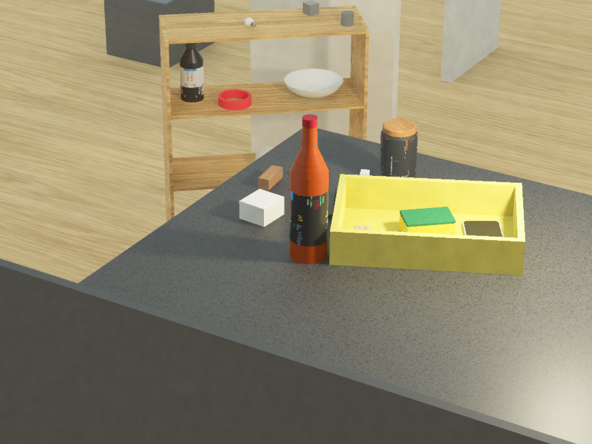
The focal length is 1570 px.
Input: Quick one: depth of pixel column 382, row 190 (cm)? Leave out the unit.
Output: 330
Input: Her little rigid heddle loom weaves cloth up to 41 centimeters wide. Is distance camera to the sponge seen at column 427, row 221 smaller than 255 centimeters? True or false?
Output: False
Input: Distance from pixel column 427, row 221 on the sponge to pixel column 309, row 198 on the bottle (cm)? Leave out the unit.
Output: 28
